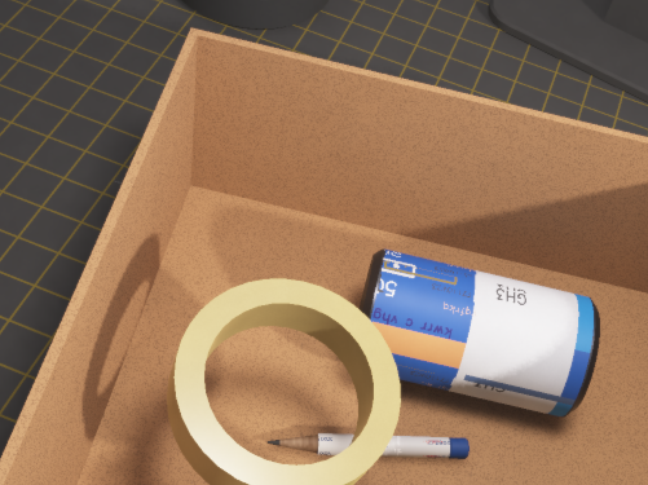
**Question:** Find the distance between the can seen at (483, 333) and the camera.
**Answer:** It's 51 centimeters away.

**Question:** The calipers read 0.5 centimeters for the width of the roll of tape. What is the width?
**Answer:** That 0.5 centimeters doesn't fit this picture. I'd estimate 10 centimeters.

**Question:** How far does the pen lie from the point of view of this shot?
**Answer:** It's about 51 centimeters away.

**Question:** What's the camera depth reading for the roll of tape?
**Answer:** 47 centimeters.

